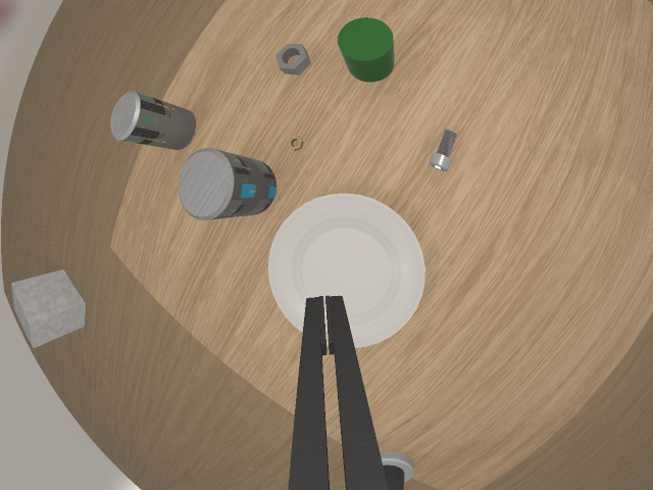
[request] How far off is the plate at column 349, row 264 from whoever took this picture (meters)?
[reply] 0.342 meters
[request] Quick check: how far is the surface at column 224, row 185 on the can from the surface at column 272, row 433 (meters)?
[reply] 1.463 meters
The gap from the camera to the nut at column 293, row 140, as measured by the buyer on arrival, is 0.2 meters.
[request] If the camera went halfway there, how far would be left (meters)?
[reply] 0.1 meters
